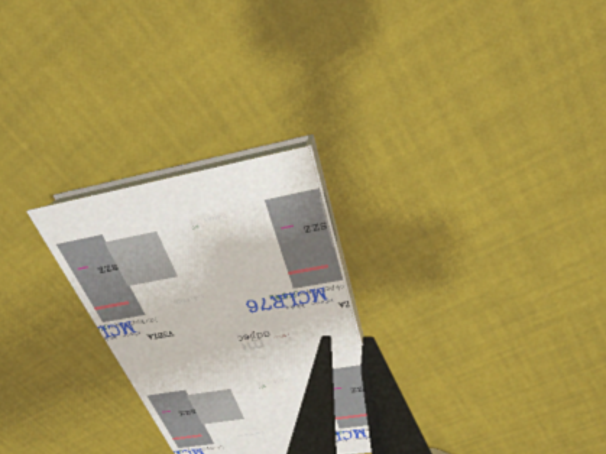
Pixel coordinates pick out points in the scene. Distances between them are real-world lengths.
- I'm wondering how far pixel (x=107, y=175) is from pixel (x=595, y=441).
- 31cm
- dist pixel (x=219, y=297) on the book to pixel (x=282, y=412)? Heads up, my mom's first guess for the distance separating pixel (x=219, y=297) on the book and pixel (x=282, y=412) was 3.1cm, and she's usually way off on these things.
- 8cm
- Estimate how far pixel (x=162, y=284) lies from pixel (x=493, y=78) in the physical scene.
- 16.4cm
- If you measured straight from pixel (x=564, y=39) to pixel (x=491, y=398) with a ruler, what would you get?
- 18.8cm
